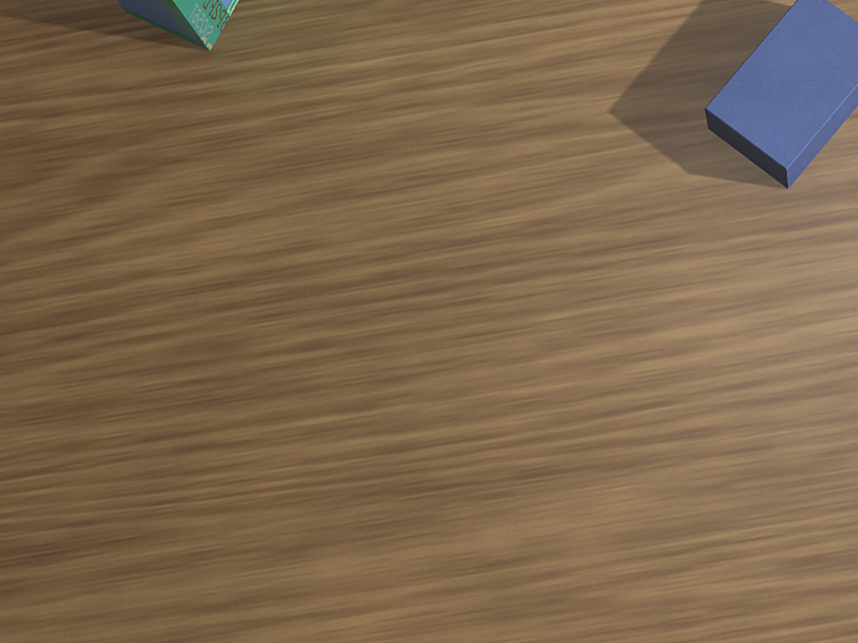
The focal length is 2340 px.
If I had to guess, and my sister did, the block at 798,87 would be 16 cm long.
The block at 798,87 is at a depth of 82 cm.
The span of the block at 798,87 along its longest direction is 6 cm.
